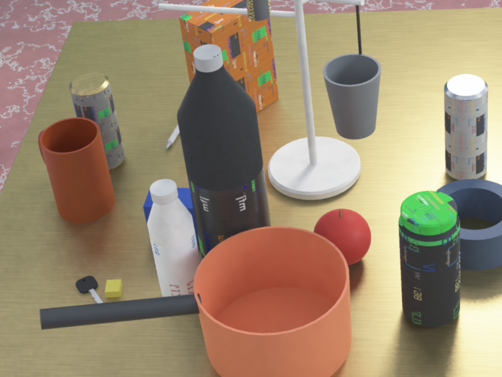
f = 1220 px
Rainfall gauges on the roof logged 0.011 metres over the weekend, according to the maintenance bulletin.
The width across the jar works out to 0.06 metres.
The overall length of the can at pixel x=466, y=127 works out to 0.14 metres.
